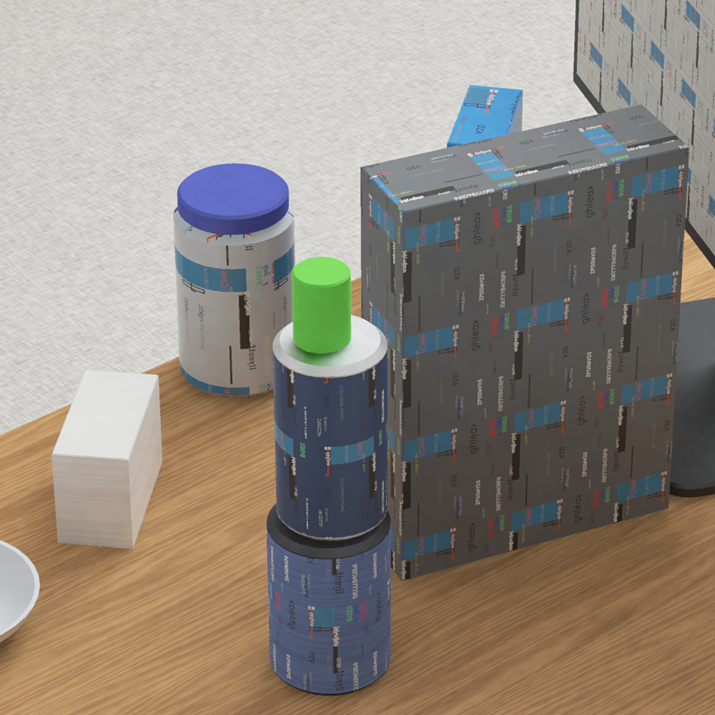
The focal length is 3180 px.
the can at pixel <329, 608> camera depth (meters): 1.88
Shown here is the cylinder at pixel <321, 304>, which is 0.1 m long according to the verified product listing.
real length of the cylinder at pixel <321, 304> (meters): 0.1
